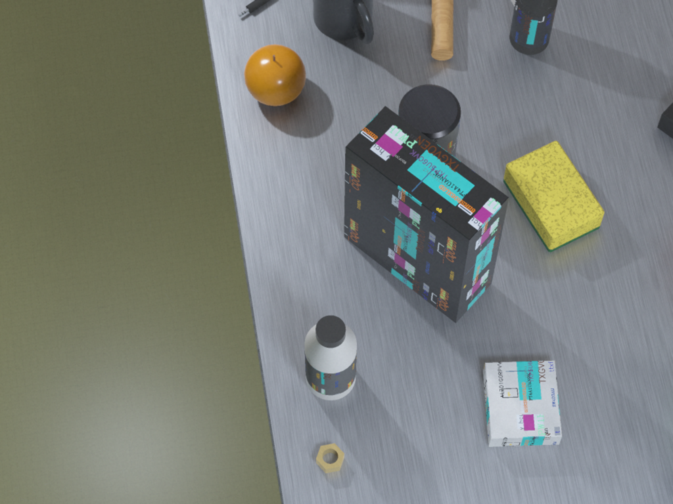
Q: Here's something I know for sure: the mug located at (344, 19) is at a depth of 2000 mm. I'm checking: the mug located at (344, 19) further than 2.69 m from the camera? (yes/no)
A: no
